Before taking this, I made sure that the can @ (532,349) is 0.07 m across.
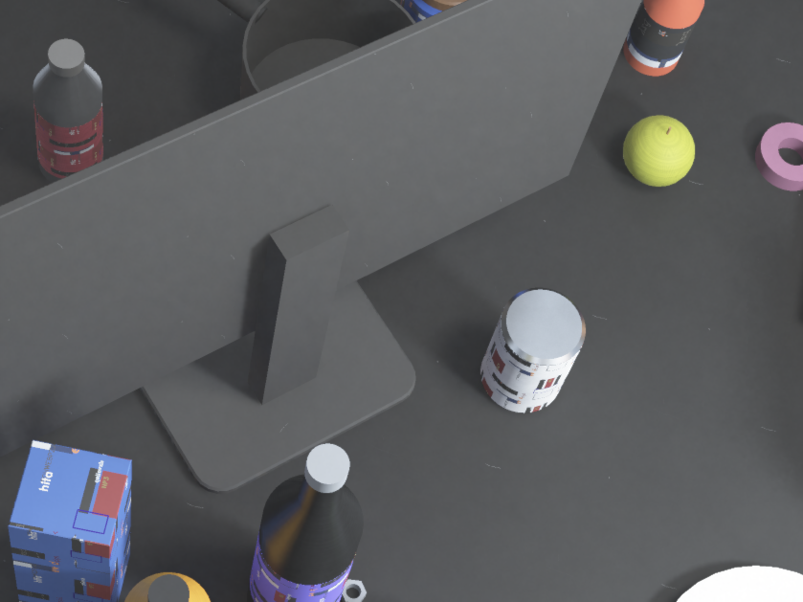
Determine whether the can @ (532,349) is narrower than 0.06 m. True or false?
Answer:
False.
